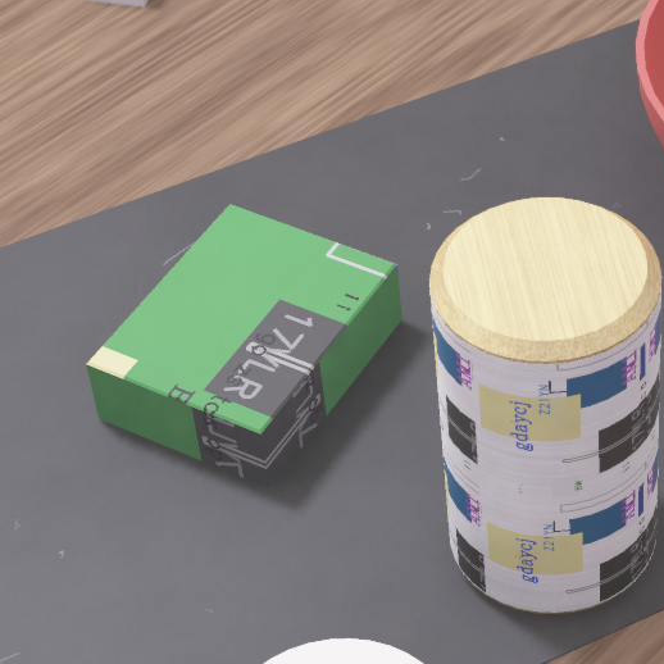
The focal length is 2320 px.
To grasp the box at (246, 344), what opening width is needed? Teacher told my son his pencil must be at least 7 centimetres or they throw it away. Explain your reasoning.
Distance from the camera ~ 78.6 cm
Opposite edges: (166, 277), (331, 407)
Size in pixels = sqrt((331 - 166)**2 + (407 - 277)**2) = 210 px
Real size = distance from the camera * size in pixels / focal length = 78.6 * 210 / 2320 = 7.1 cm
